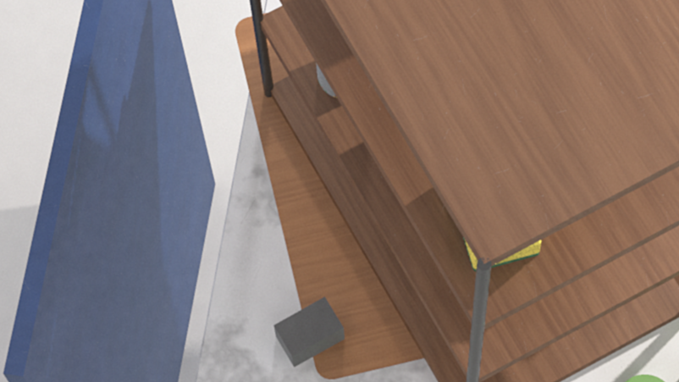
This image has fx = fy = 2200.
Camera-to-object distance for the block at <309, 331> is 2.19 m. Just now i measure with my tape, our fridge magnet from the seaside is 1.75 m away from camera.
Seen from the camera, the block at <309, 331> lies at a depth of 2.19 m.
